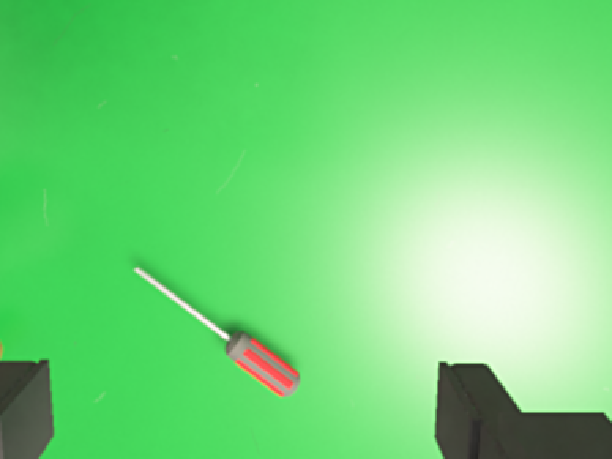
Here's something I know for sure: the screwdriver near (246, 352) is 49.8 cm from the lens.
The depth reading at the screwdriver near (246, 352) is 49.8 cm.
